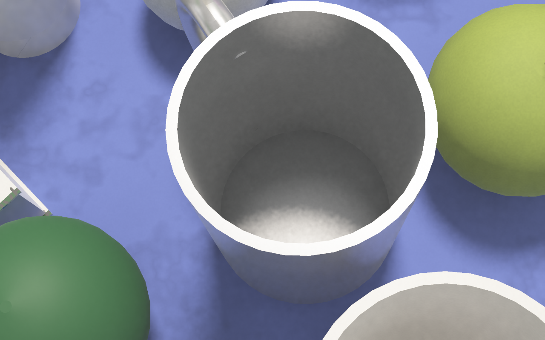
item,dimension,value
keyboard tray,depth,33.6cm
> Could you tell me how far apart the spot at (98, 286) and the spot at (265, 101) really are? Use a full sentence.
The spot at (98, 286) and the spot at (265, 101) are 8.2cm apart.
